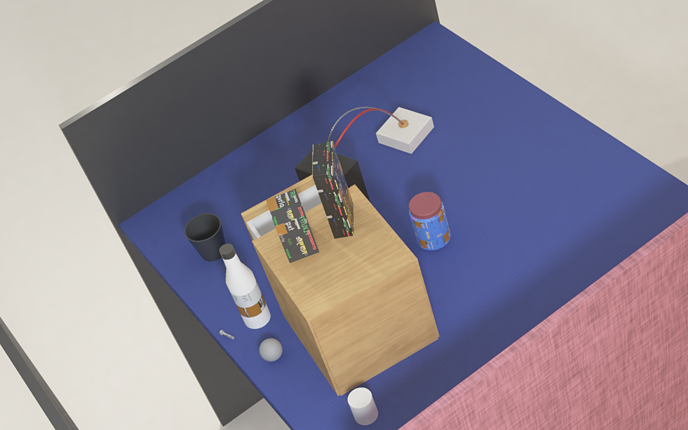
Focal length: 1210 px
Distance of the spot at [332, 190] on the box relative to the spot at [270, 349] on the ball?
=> It comes to 41 cm.
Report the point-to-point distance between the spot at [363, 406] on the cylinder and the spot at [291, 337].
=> I get 30 cm.
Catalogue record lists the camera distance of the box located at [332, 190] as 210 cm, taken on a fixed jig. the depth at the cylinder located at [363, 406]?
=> Depth: 214 cm.
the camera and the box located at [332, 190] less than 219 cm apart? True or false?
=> true
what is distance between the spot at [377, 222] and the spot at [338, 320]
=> 20 cm
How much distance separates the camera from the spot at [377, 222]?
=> The camera is 219 cm from the spot at [377, 222].
